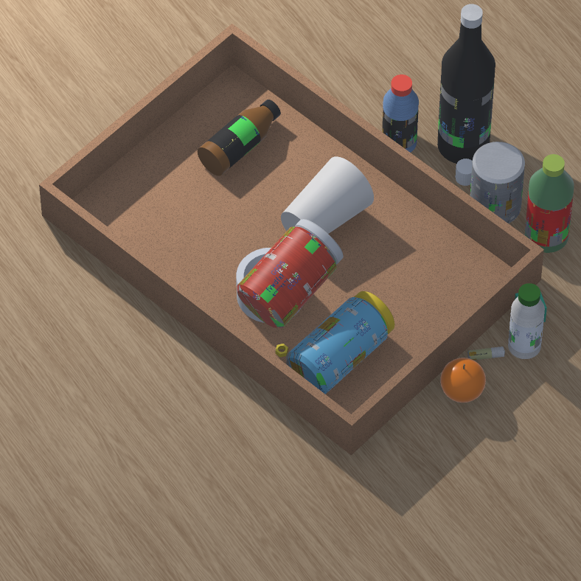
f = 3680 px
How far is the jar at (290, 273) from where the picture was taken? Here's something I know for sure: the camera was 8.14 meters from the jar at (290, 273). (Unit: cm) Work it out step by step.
Depth: about 814.0 cm (your figure)
Answer: 814.0 cm
